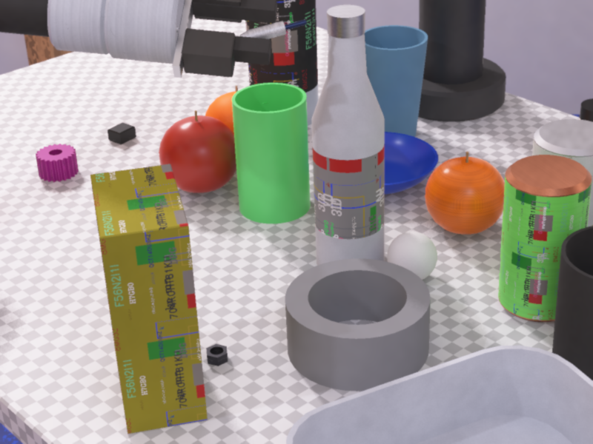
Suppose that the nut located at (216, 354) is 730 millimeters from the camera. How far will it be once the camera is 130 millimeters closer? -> 600 millimeters
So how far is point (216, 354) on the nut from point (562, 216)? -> 233 millimeters
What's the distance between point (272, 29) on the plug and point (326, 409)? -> 246 millimeters
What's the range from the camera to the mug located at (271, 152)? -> 856 millimeters
